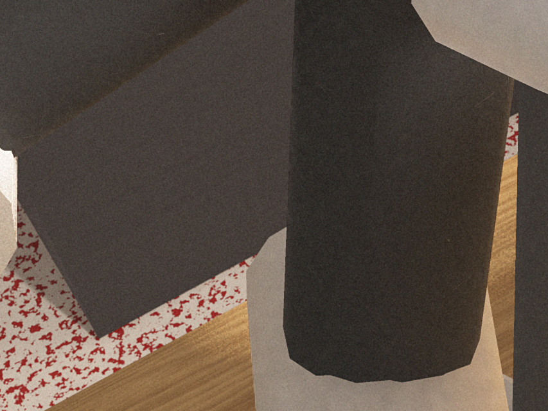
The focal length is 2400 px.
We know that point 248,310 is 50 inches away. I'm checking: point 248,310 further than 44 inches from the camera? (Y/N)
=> Y.
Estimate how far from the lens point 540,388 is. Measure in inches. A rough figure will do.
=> Depth: 34 inches.
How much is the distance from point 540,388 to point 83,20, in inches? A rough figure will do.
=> 10 inches
